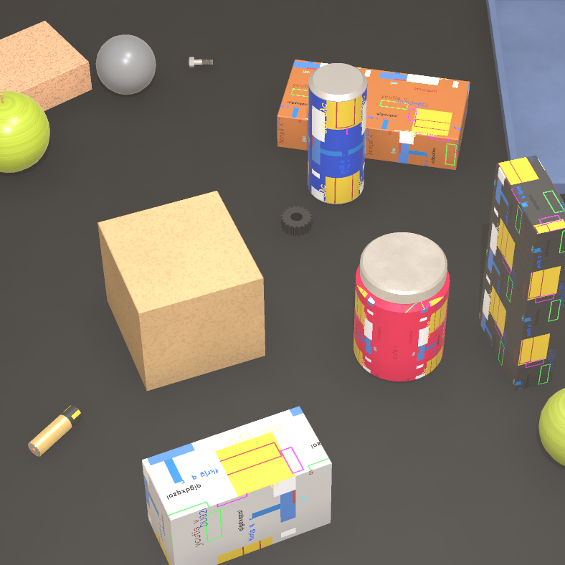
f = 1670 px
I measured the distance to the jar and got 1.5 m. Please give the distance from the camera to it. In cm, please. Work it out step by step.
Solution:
Distance from the camera = 150.0 cm (your figure)
Answer: 150.0 cm
